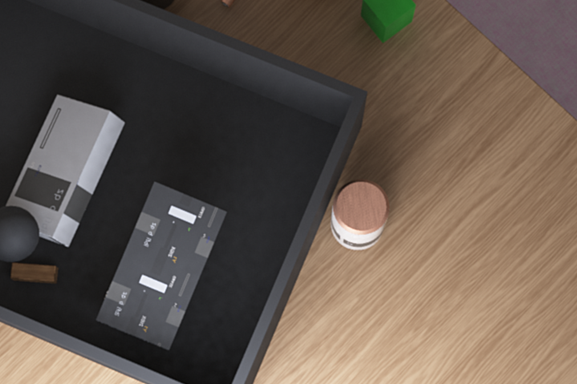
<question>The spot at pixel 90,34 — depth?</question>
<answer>6.4 feet</answer>
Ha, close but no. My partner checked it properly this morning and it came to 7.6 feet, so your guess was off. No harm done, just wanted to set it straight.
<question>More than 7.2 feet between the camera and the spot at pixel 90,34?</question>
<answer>yep</answer>
